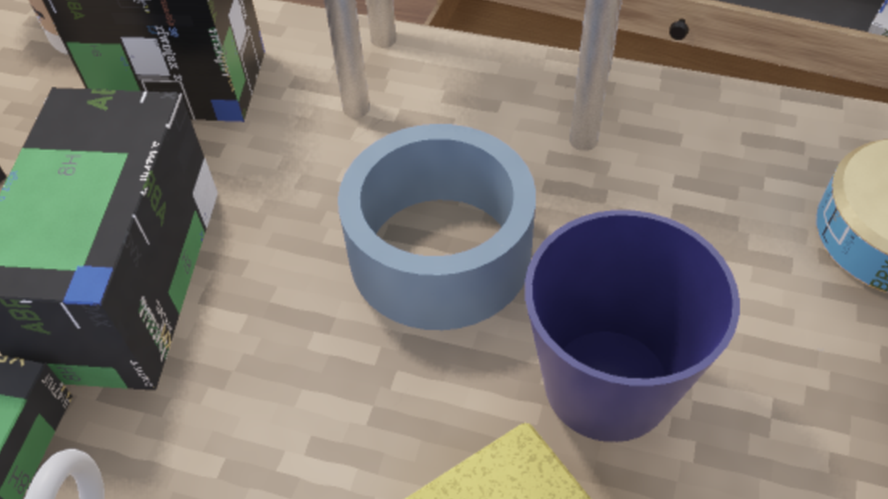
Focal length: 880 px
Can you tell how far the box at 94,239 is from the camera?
about 15.3 in
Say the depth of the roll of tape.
about 18.9 in
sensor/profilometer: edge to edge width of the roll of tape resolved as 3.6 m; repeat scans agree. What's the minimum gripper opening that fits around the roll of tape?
It looks closer to 3.6 in, so I'd double-check that 3.6 m.
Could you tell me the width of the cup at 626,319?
about 3.4 in
